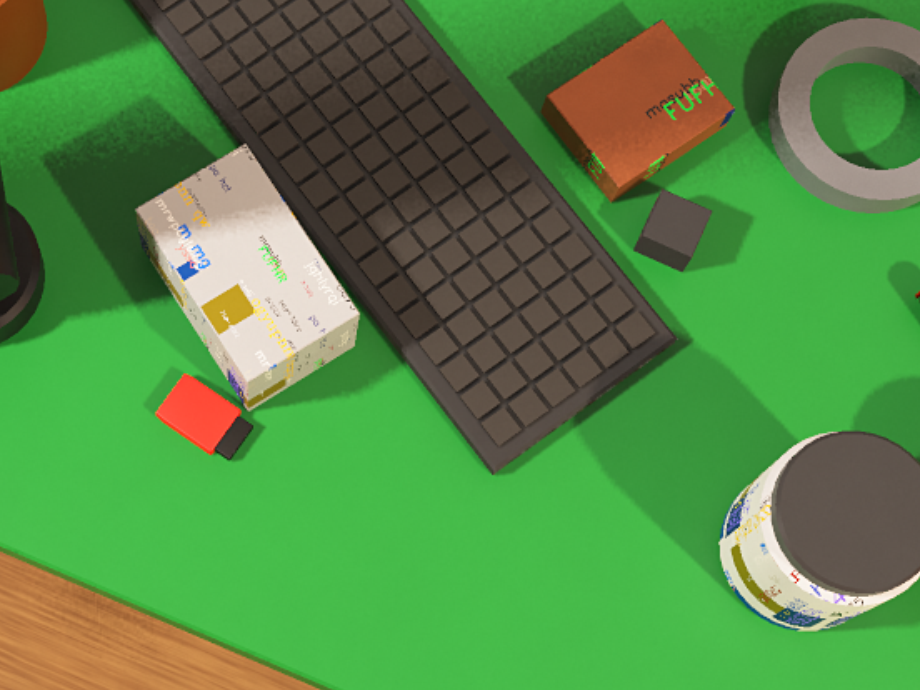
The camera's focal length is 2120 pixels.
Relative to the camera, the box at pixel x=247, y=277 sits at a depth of 1.15 m.
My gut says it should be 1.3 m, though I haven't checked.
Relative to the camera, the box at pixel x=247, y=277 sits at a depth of 1.15 m.
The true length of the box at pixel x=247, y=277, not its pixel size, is 0.13 m.
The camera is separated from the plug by 1.19 m.
